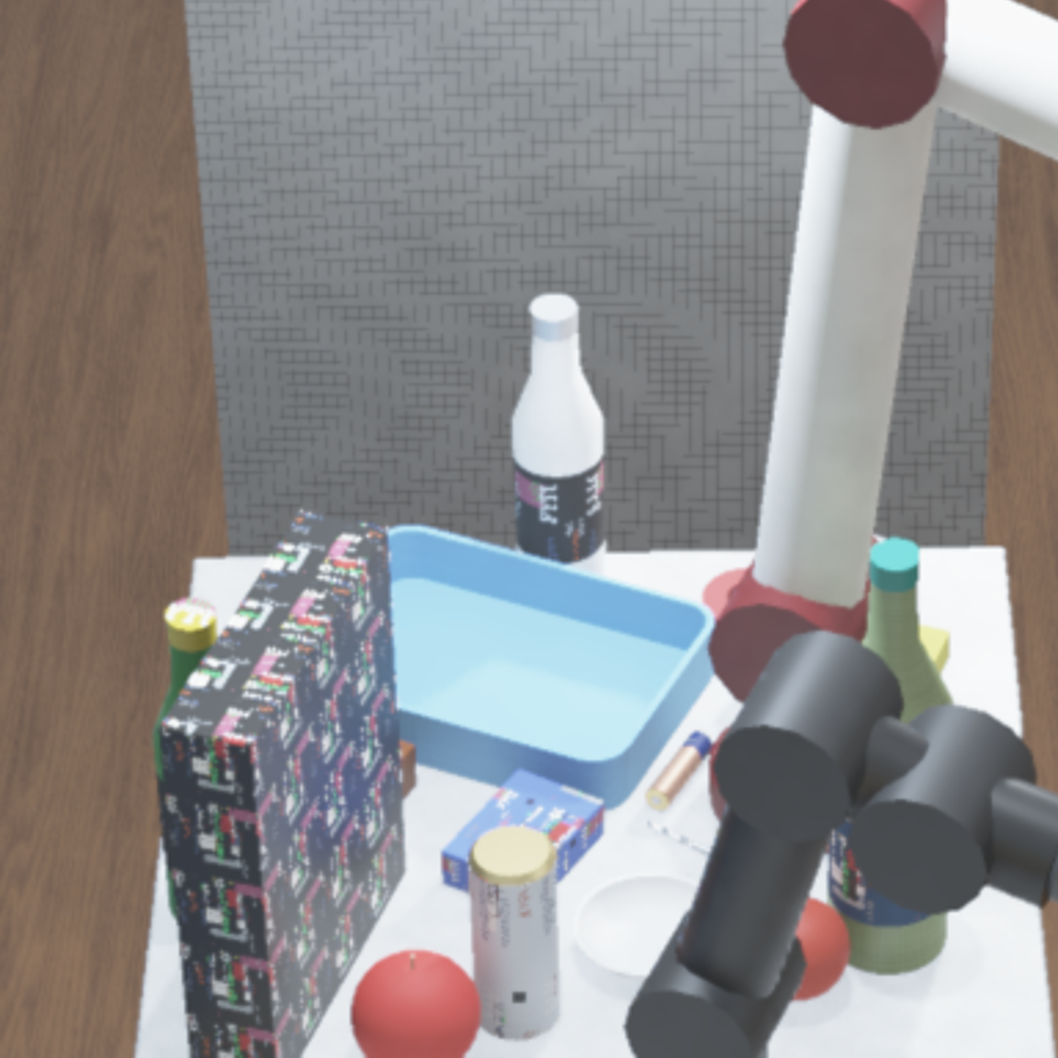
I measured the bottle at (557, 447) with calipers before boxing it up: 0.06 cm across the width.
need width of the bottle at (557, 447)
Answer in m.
That 0.06 cm doesn't fit this picture. I'd estimate 0.06 m.

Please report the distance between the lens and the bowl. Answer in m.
3.03 m

